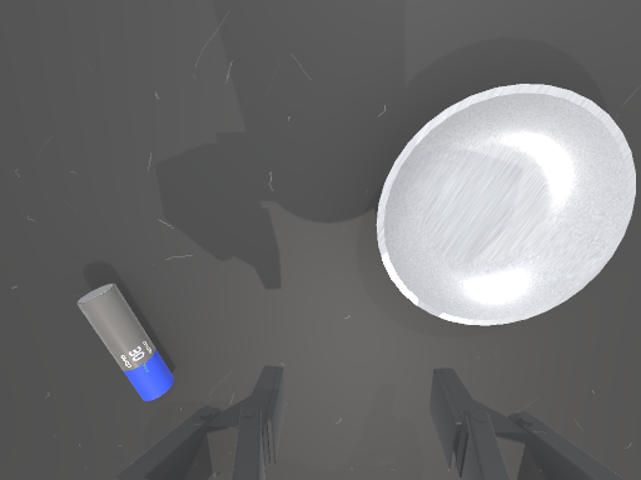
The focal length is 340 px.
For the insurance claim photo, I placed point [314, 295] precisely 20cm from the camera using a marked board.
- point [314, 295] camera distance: 20cm.
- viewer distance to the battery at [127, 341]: 19.4cm.
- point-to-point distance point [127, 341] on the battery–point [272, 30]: 17.8cm.
